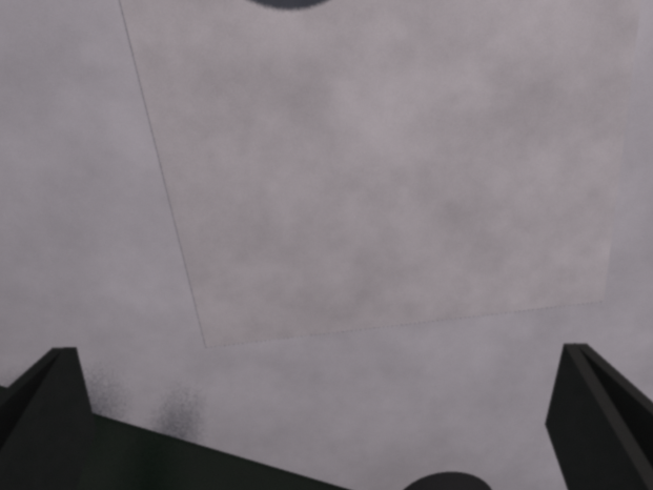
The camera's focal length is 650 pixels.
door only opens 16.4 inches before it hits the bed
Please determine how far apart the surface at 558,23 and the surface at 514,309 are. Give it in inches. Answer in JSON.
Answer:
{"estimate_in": 7.8}
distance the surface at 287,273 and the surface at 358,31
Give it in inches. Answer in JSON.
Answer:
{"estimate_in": 6.5}
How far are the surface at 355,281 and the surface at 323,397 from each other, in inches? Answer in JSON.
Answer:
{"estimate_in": 4.3}
